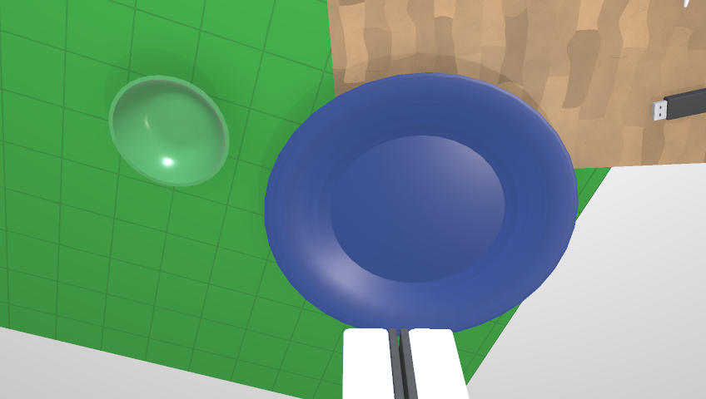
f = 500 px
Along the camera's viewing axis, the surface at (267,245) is 47 cm out.
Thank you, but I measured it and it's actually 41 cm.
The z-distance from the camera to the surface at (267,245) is 41 cm.
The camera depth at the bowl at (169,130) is 36 cm.
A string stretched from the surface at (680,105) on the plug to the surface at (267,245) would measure 31 cm.
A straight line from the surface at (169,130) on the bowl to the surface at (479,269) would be 26 cm long.
